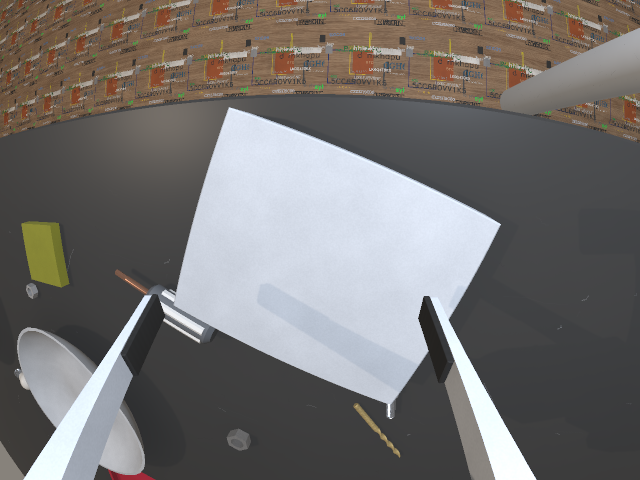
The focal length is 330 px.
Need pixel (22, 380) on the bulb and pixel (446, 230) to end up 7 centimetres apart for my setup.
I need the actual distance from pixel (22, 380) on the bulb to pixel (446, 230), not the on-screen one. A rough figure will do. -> Roughly 47 centimetres in a straight line.
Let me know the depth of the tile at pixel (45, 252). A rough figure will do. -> The tile at pixel (45, 252) sits about 21 centimetres away.
